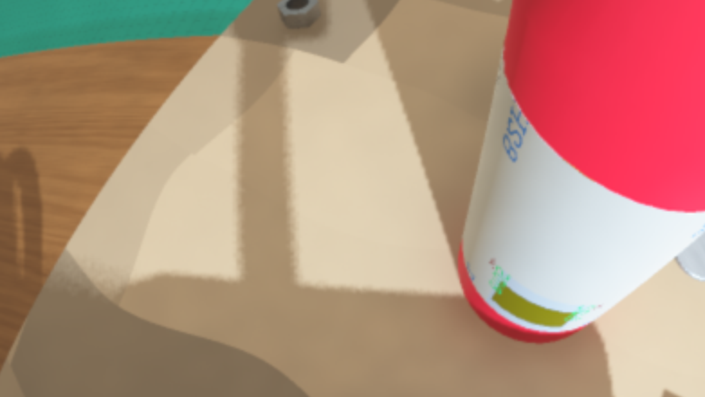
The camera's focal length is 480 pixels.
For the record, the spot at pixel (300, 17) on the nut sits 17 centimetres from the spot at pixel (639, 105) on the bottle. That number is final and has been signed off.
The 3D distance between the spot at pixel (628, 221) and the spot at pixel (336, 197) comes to 10.5 centimetres.
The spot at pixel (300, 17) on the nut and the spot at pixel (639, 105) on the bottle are 17 centimetres apart.
